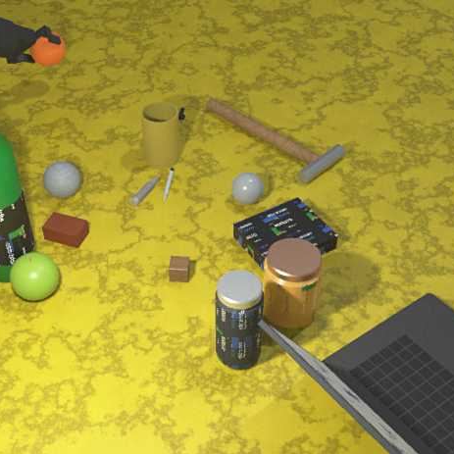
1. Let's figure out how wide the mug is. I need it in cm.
6.4 centimeters
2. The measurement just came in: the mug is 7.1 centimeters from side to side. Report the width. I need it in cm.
7.1 centimeters
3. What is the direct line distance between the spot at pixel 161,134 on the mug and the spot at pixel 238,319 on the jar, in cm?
53.4 centimeters
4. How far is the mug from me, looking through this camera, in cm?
154.7 centimeters
